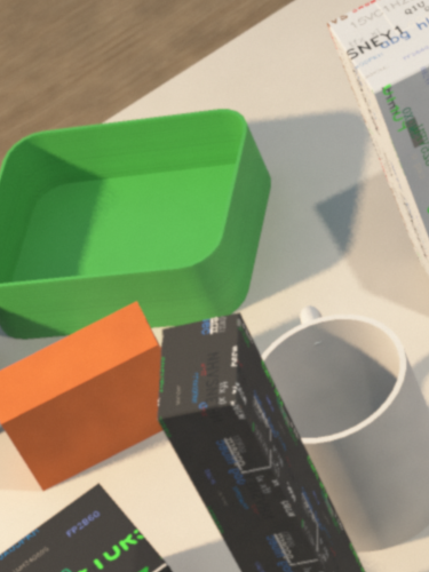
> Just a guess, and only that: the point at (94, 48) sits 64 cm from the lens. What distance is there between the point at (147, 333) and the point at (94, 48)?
My estimate is 167 cm.
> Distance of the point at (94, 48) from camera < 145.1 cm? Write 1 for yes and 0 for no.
0
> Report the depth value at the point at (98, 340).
That's 117.2 cm.
